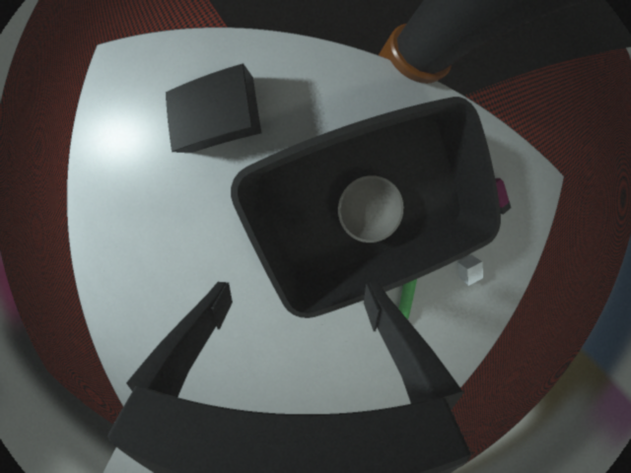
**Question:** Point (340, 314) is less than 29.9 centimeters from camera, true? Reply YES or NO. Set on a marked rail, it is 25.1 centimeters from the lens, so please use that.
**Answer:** YES

